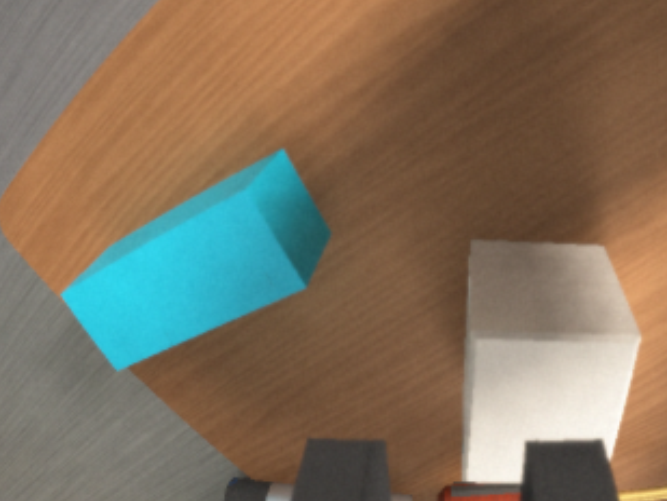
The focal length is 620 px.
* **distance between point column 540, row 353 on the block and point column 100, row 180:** 129 millimetres
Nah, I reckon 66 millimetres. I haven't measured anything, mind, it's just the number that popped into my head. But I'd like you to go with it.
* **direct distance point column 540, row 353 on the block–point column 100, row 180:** 129 millimetres
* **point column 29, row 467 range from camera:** 246 millimetres
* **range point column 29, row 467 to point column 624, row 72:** 275 millimetres
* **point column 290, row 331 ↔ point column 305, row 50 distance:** 81 millimetres
